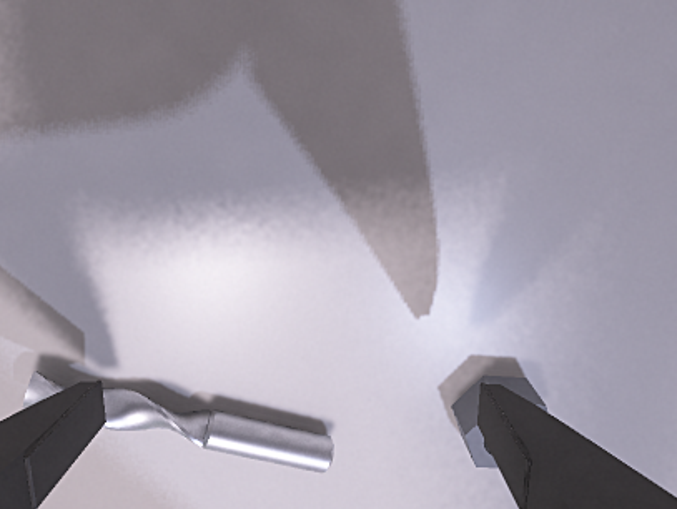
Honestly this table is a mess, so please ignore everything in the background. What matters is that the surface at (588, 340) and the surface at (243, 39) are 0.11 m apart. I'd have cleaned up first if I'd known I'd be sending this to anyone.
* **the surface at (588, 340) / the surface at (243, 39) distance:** 0.11 m
